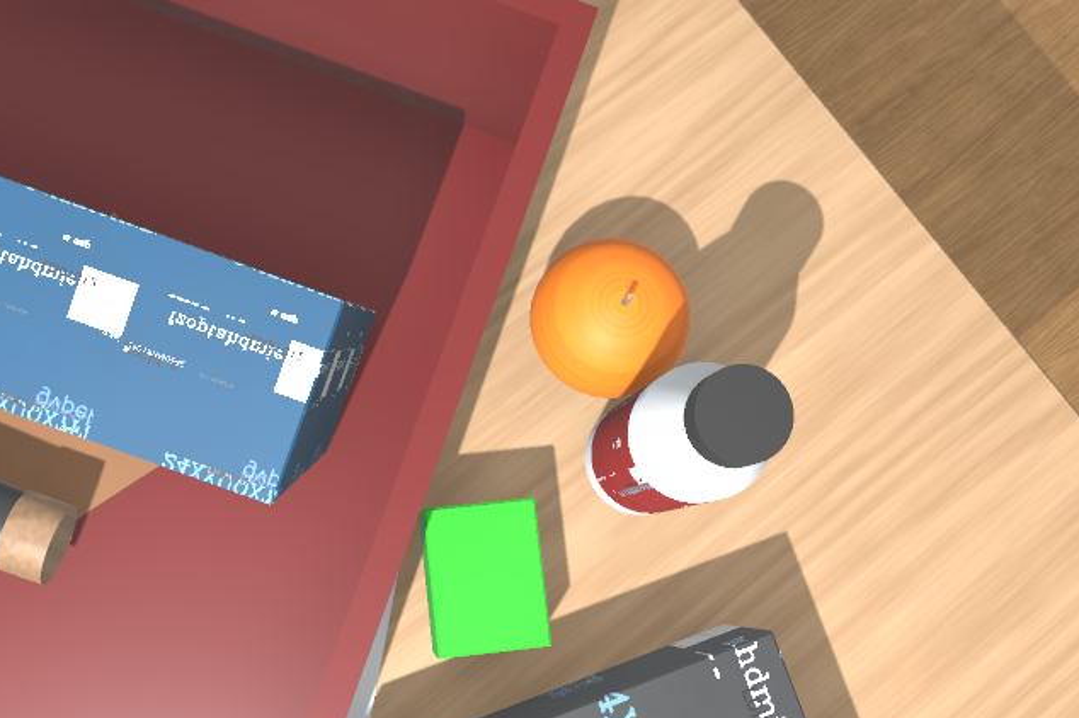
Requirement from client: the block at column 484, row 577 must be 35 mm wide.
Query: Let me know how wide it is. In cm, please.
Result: About 4.2cm.
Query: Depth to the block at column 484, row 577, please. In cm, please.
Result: About 47.3cm.
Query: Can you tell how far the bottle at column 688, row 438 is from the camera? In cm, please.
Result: About 39.3cm.
